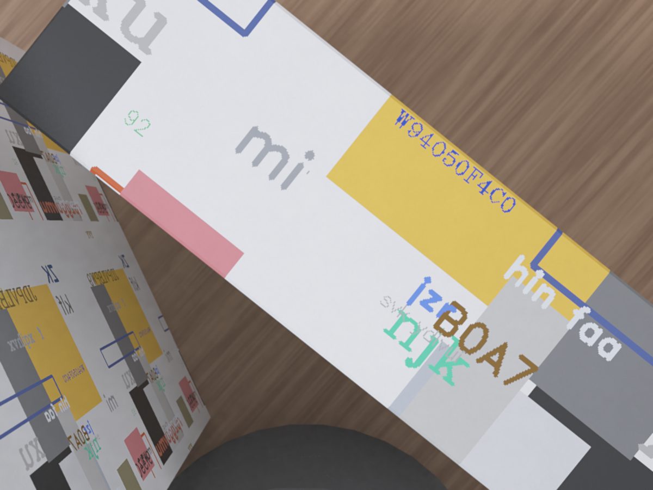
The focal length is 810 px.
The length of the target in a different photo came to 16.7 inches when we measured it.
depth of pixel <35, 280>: 9.1 inches.
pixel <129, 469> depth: 9.3 inches.
